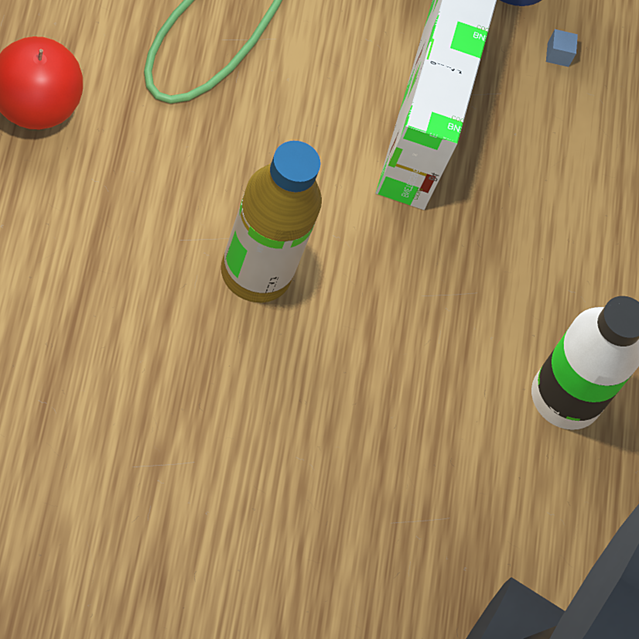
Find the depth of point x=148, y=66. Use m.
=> 1.41 m.
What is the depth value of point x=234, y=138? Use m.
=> 1.41 m.
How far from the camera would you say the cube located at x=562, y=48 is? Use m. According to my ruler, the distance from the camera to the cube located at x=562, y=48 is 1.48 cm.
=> About 1.48 m, going by the photo. Is 1.48 cm a typo?
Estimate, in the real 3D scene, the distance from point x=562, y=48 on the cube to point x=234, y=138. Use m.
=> 0.26 m.
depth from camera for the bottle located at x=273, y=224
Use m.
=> 1.26 m.
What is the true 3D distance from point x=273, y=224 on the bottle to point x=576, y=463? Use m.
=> 0.27 m.
